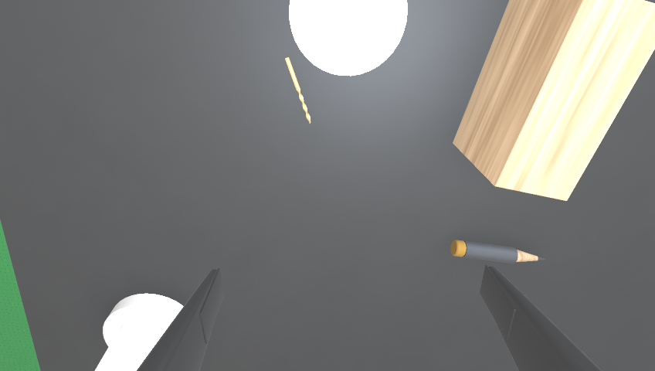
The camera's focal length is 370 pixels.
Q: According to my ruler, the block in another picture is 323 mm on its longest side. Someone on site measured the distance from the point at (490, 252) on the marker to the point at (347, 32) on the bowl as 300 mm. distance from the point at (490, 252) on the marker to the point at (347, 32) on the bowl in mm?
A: 300
